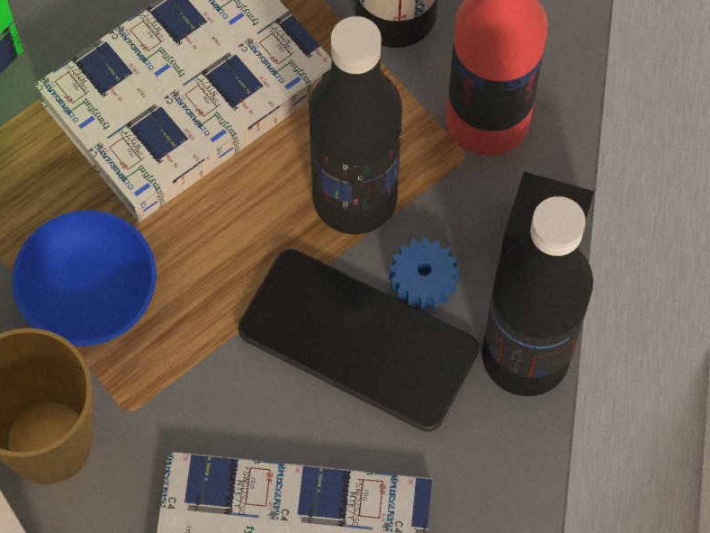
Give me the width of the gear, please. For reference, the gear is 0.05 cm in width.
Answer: Roughly 0.05 metres. The 0.05 cm figure must have the wrong number or unit.
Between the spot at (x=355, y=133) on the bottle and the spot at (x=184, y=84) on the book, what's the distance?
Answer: 0.2 metres
